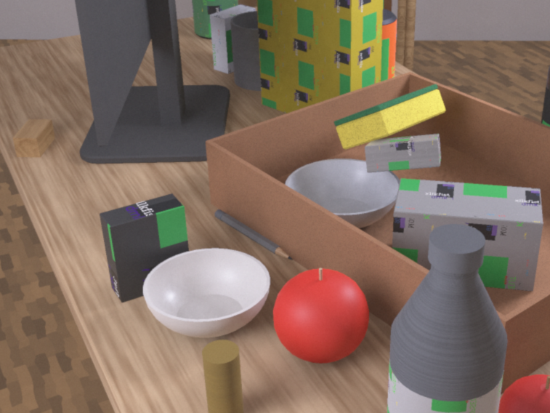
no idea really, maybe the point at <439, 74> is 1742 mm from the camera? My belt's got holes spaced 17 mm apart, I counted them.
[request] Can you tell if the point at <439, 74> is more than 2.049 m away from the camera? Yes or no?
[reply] Yes.
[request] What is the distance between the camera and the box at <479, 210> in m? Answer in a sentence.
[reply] The box at <479, 210> sits 0.75 m from the camera.
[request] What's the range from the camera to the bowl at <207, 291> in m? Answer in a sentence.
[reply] The bowl at <207, 291> is at a depth of 0.78 m.
